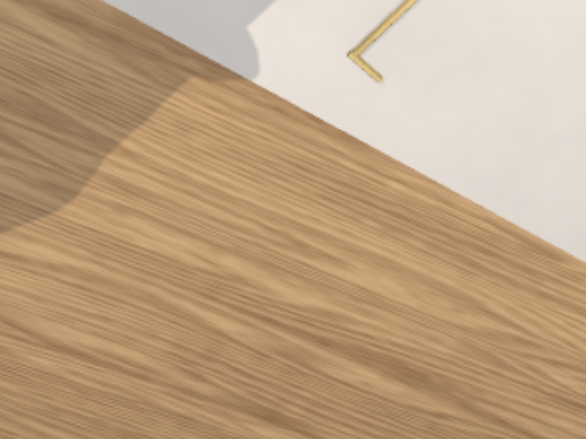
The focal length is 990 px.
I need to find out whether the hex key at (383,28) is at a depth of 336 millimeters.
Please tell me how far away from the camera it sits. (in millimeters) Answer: The camera sees the hex key at (383,28) at a depth of 413 millimeters.
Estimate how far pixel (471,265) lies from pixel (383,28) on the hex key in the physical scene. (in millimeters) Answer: A straight line from pixel (383,28) on the hex key to pixel (471,265) would be 140 millimeters long.
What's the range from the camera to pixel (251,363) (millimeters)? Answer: Pixel (251,363) sits 536 millimeters from the camera.
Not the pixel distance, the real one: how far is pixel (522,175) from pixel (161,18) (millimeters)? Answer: As the crow flies, pixel (522,175) to pixel (161,18) is 178 millimeters.
